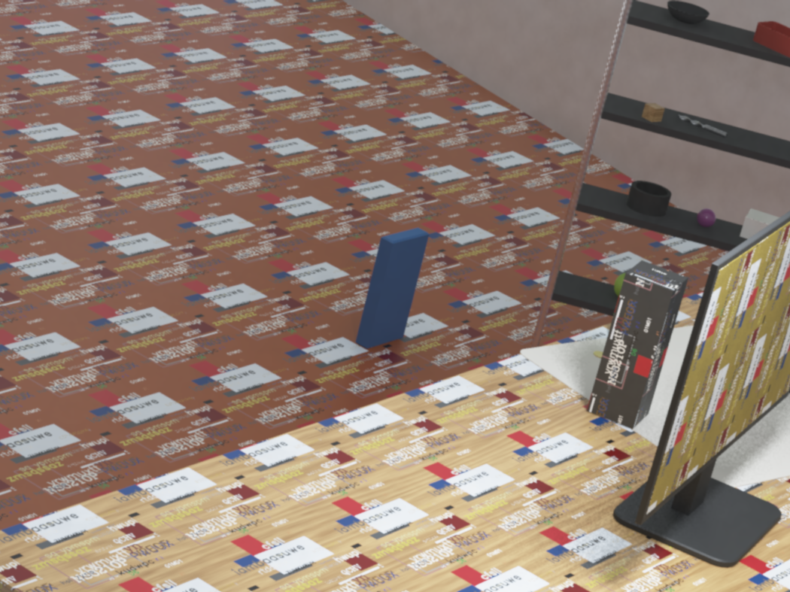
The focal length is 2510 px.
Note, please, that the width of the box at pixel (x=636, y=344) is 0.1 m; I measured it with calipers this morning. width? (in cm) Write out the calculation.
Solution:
Real size = 10.0 cm (given)
No estimate is needed, so the answer is 10.0 cm.
